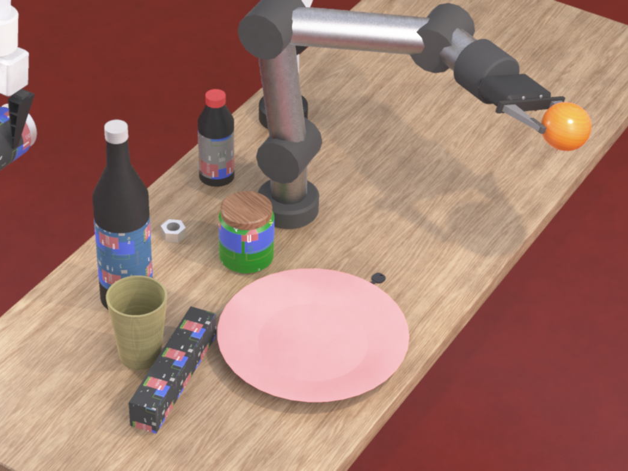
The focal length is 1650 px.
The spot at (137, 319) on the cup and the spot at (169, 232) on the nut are 0.3 m apart.
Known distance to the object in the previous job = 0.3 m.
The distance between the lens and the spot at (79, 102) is 3.8 m.
